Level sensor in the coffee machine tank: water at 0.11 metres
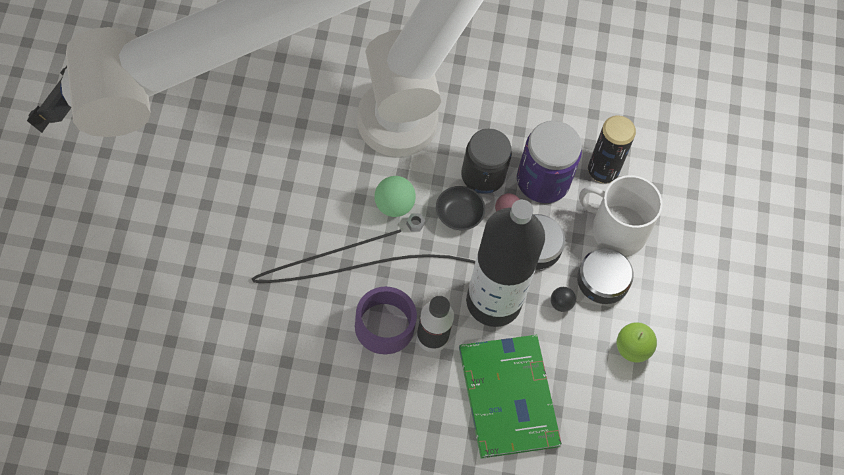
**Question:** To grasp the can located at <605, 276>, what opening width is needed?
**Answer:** About 0.08 metres

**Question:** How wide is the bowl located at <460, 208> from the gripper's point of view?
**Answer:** About 0.08 metres

